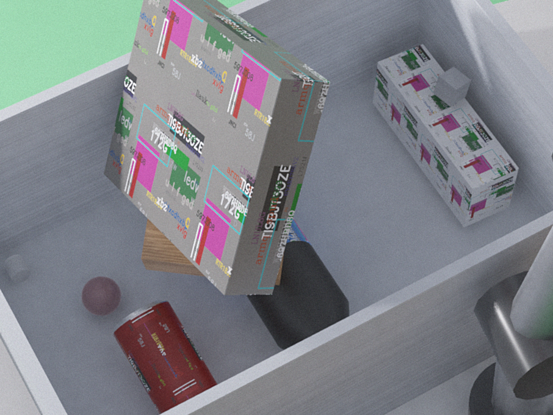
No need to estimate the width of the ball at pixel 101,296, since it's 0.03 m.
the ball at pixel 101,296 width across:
0.03 m.
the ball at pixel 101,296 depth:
1.24 m.
